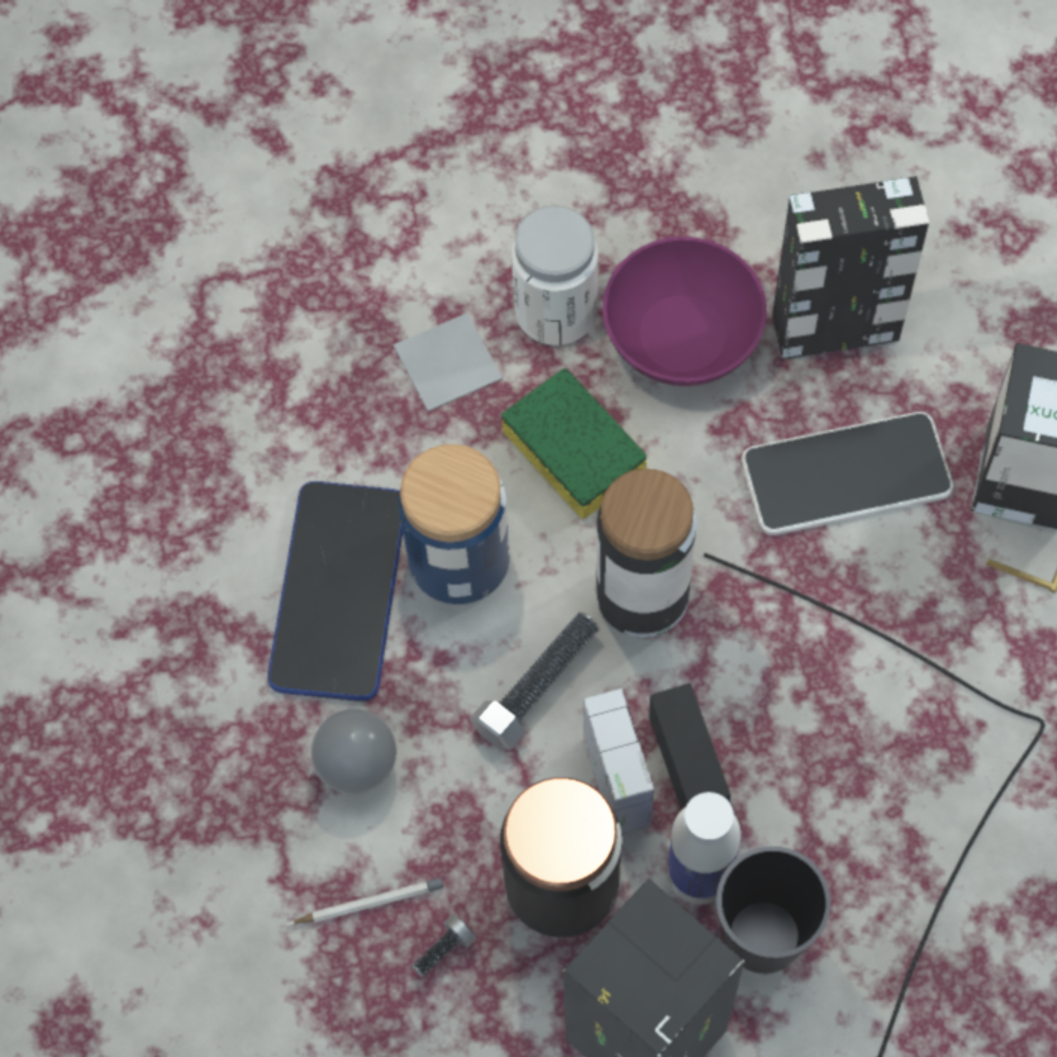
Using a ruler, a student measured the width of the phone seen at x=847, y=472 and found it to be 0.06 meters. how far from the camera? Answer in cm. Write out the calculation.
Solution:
Physical size ≈ 6.0 cm (as stated)
Endpoints: (838, 429), (856, 516)
Size in pixels = sqrt((856 - 838)^2 + (516 - 429)^2) = 89 px
Focal length ≈ 2420 px
Distance from the camera = focal length * physical size / size in pixels = 2420 * 6.0 / 89 = 163.1 cm
